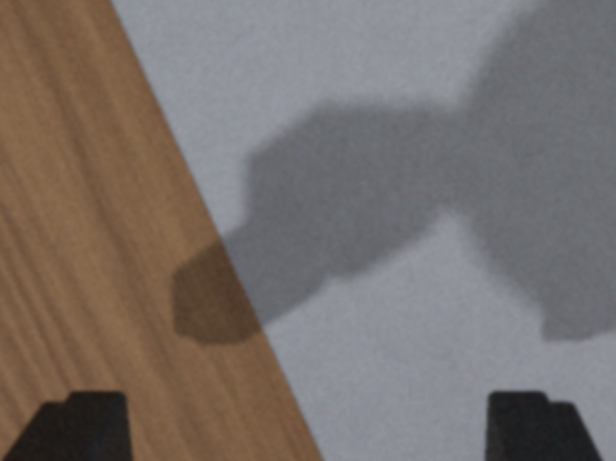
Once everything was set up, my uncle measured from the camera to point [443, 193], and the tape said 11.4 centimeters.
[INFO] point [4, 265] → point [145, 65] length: 4.3 centimeters.
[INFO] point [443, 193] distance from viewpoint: 11.4 centimeters.
